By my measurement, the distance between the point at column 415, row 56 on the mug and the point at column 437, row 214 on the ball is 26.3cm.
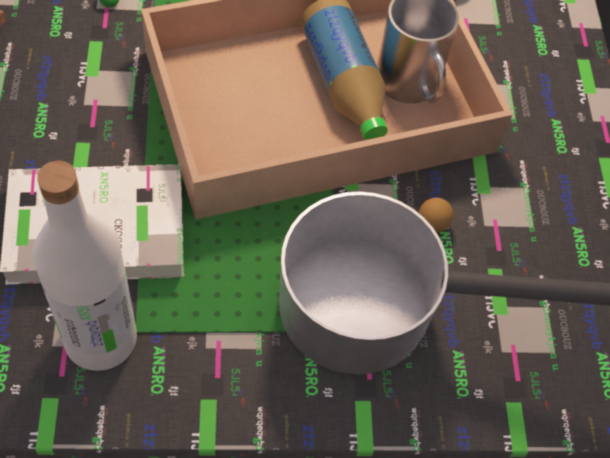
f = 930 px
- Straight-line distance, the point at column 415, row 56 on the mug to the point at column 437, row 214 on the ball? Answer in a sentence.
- The 3D distance between the point at column 415, row 56 on the mug and the point at column 437, row 214 on the ball comes to 26.3cm.
